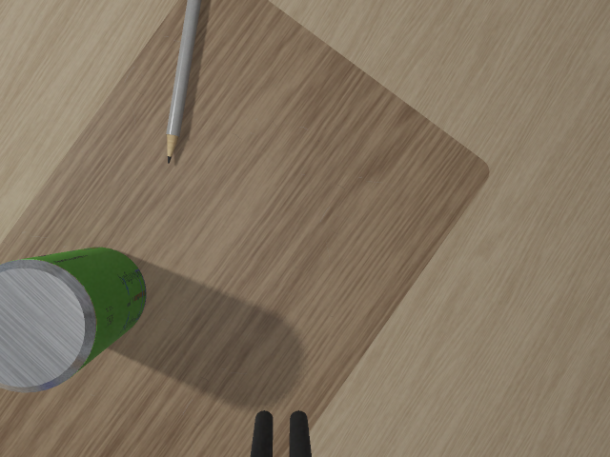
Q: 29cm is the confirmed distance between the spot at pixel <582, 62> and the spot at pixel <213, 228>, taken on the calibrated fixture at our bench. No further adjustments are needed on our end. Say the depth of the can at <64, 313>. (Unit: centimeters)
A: 25.7
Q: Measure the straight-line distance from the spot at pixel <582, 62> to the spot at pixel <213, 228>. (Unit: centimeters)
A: 29
